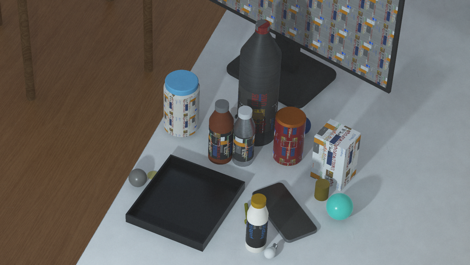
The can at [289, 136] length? 13 cm
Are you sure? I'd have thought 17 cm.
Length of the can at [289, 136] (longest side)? 13 cm
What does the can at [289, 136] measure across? 6 cm
